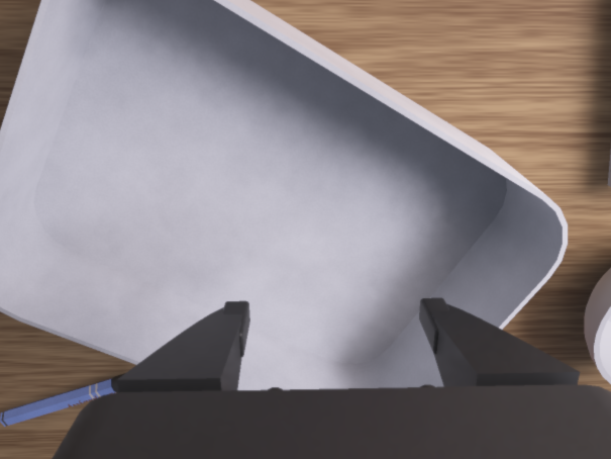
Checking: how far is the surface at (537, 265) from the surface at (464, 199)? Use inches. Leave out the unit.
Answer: 2.1
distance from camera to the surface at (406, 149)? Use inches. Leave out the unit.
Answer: 9.4
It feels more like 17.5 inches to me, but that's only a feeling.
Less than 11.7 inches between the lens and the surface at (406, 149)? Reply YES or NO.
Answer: YES
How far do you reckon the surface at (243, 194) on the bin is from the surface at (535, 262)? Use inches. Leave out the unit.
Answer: 5.5
